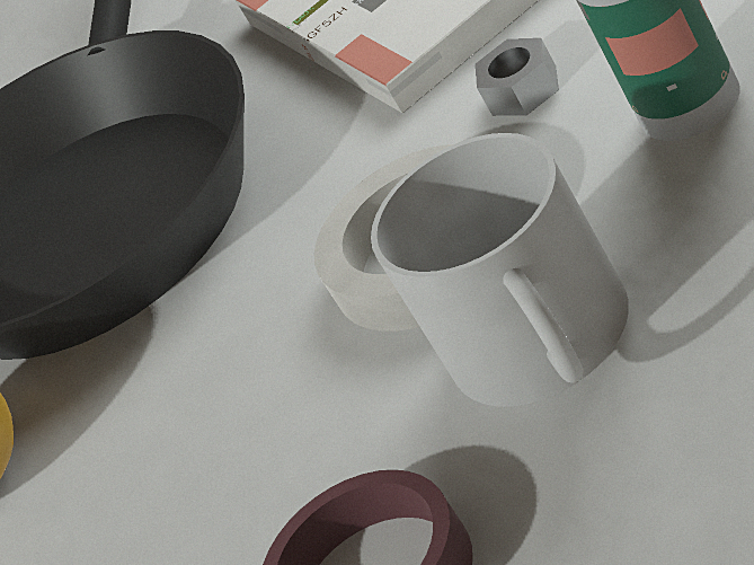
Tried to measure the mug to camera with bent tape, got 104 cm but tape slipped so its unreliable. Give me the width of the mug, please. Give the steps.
Distance from the camera ≈ 109.7 cm
Opposite edges: (415, 318), (587, 223)
Apparent size = √((587 - 415)² + (318 - 223)²) = 196 px
Focal length ≈ 2440 px
True size = distance from the camera · apparent size / focal length = 109.7 · 196 / 2440 = 8.8 cm
